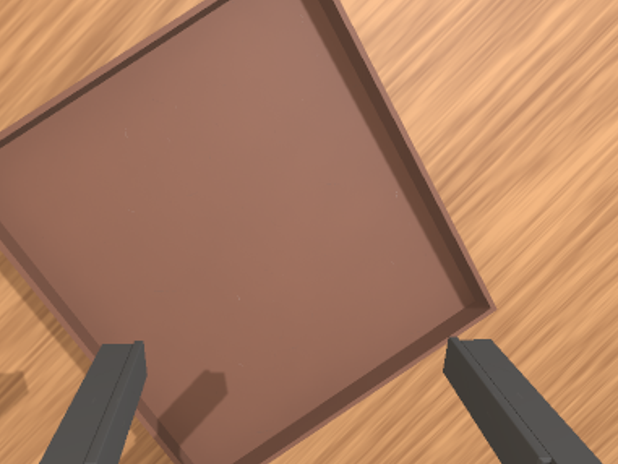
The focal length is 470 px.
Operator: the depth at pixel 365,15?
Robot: 19 cm.
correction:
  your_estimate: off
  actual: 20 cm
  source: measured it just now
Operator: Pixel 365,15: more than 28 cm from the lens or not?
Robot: No.
